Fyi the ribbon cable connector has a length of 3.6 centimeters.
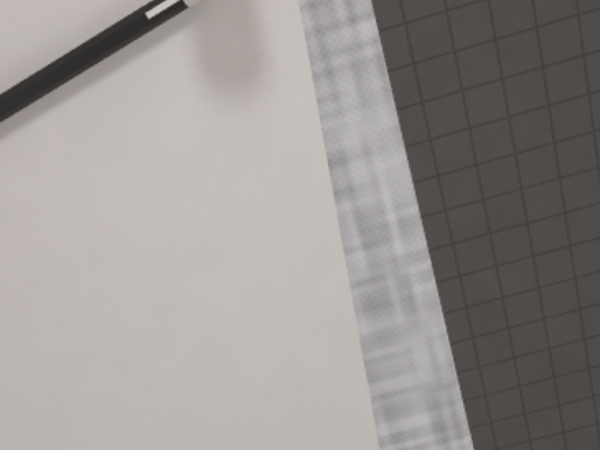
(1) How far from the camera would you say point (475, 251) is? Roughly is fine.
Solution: The distance between the lens and point (475, 251) is 134 centimeters.
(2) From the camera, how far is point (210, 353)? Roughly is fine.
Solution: Along the camera's viewing axis, point (210, 353) is 31 centimeters out.
